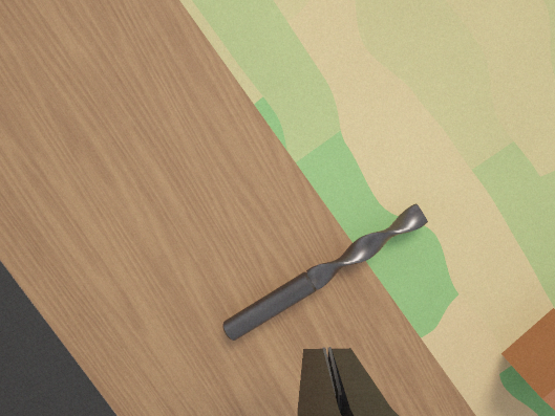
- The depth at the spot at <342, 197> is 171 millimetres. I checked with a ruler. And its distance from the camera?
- 171 millimetres
